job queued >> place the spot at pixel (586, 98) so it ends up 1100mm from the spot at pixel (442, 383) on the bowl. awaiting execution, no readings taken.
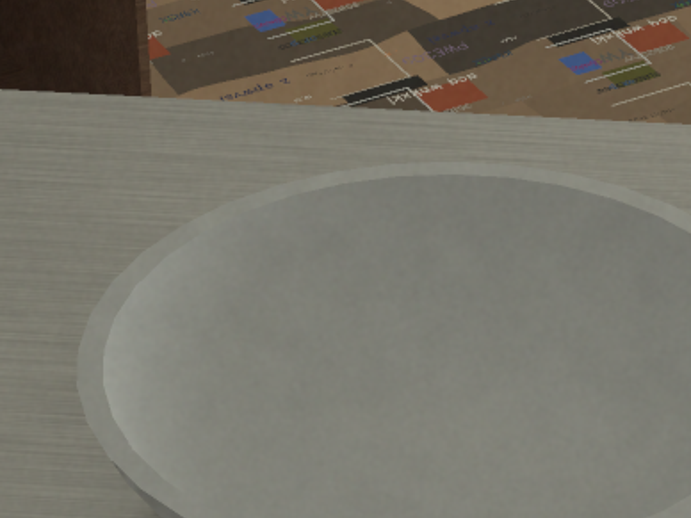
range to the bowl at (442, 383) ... 494mm.
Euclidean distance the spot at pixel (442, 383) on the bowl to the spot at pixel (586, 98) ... 2242mm.
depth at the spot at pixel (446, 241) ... 503mm.
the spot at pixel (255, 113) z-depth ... 557mm.
